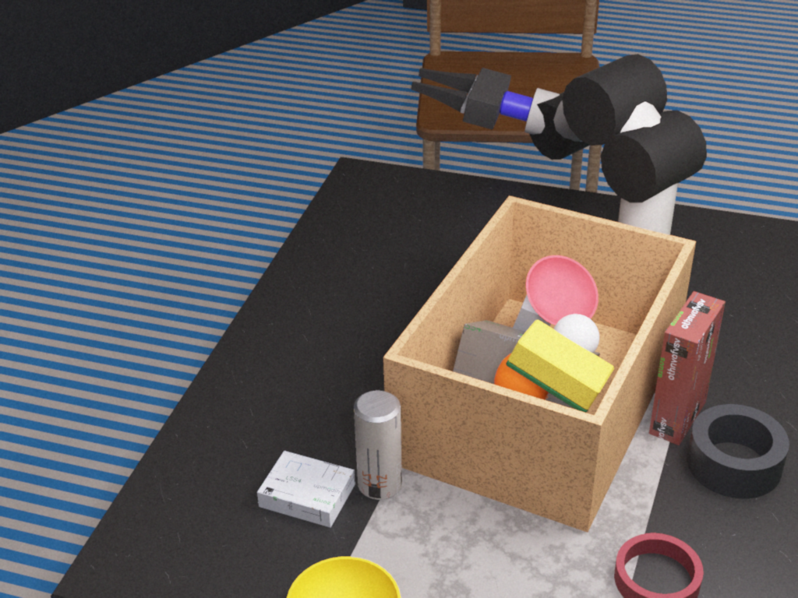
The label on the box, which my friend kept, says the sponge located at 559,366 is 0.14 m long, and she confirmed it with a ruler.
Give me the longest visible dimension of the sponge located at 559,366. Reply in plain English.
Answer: The answer is 0.14 m.
